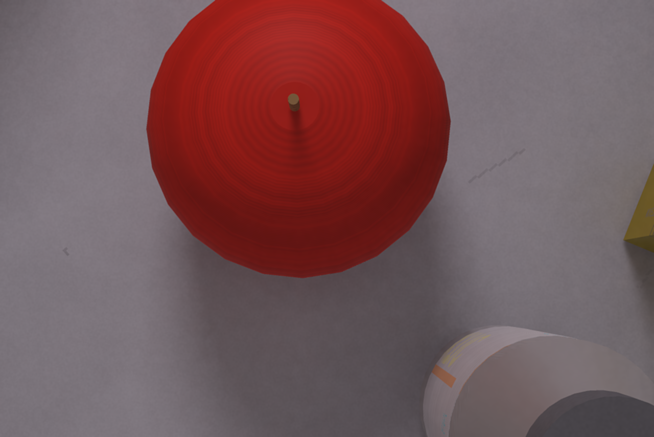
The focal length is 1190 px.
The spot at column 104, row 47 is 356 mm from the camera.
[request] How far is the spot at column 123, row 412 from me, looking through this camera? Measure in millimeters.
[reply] about 349 millimeters
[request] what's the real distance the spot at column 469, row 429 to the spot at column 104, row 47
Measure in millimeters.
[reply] about 176 millimeters
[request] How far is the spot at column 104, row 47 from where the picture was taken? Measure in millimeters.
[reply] 356 millimeters
